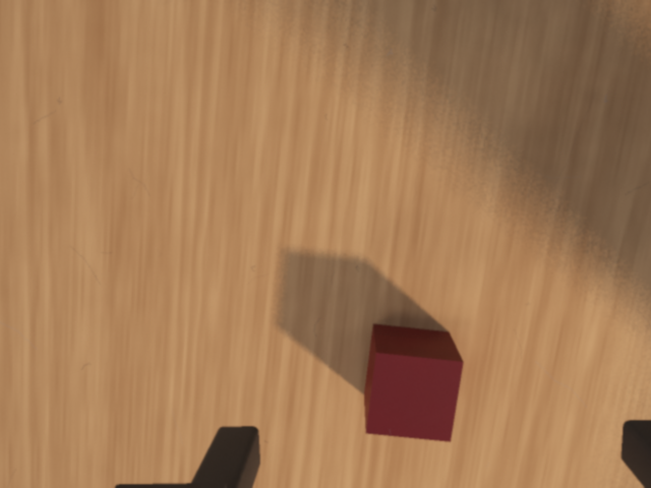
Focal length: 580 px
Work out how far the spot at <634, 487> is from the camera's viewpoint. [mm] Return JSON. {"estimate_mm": 251}
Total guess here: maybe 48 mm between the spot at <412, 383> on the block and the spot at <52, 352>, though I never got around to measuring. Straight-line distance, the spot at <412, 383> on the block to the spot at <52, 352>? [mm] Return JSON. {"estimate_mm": 150}
